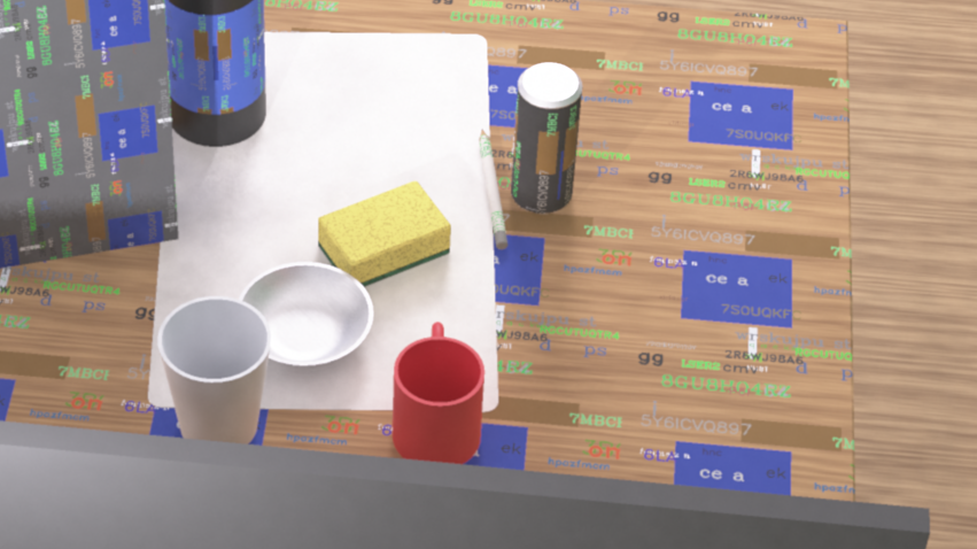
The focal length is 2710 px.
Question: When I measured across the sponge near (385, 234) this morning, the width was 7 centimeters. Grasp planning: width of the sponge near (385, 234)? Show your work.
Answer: Physical size = 7.0 cm (as stated)
No estimate is needed, so the answer is 7.0 cm.
